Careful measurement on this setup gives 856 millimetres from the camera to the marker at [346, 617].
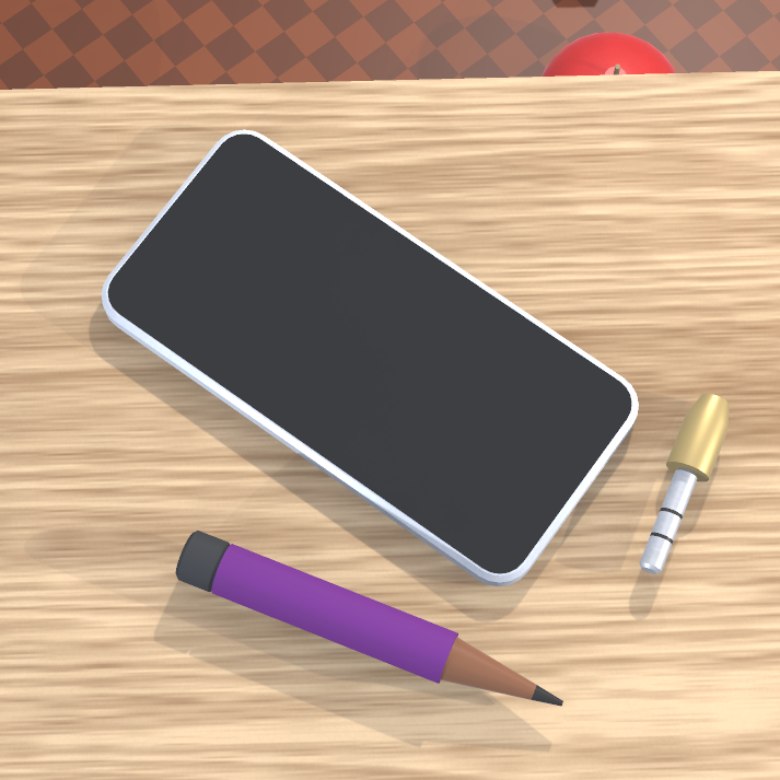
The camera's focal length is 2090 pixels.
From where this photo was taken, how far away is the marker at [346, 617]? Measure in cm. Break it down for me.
Depth = 85.6 cm, as given
So the depth is 85.6 cm.
